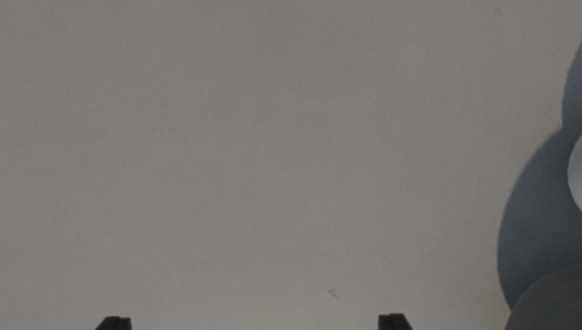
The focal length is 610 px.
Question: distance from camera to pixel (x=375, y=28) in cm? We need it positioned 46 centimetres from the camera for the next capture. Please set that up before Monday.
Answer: Its depth is about 18.9 centimetres.

